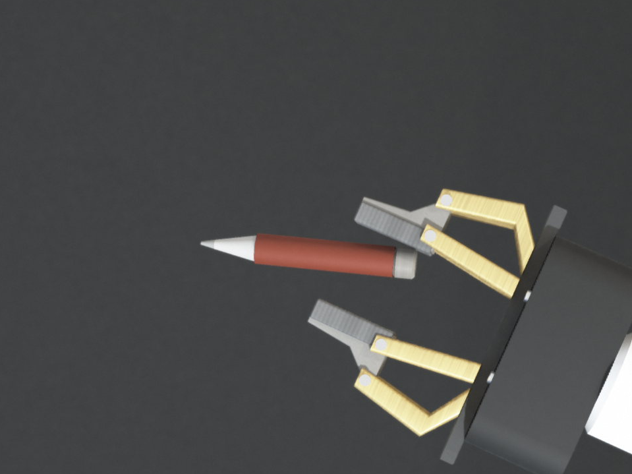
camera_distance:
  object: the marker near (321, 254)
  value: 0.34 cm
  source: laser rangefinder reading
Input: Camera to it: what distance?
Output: Roughly 61.5 cm. The 0.34 cm figure must have the wrong number or unit.
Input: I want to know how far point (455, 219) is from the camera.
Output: approx. 173.7 cm
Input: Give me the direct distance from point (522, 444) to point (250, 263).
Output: approx. 114.9 cm
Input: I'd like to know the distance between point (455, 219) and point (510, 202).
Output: approx. 113.7 cm
